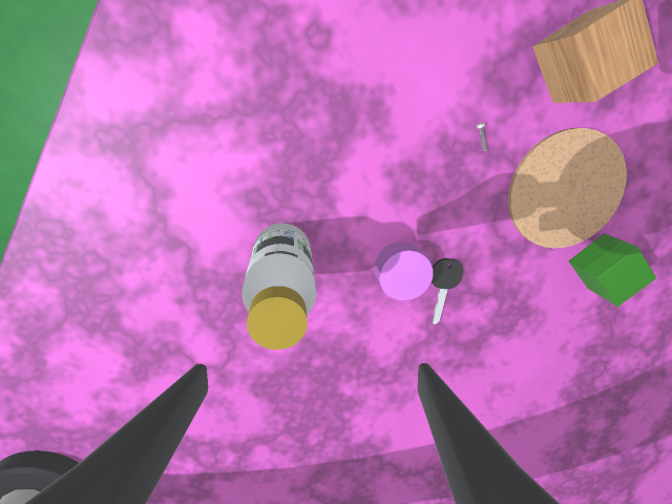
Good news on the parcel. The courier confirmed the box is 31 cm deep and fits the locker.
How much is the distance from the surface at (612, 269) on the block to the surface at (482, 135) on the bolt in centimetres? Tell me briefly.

Straight line: 14 cm.

